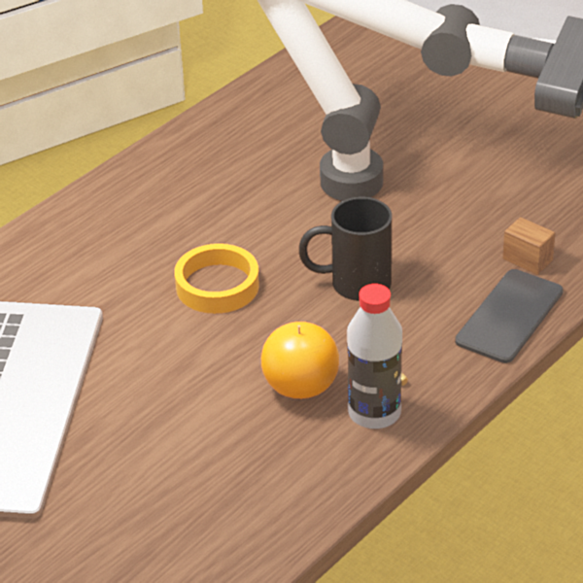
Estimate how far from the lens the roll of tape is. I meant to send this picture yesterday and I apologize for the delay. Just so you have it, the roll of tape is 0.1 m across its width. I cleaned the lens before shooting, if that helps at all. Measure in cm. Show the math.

Physical size = 10.0 cm (your figure)
Edges: (175, 278), (257, 278)
Size in pixels = 257 − 175 = 82 px
Focal length ≈ 1790 px
Depth = focal length × physical size / size in pixels = 1790 × 10.0 / 82 = 218.3 cm
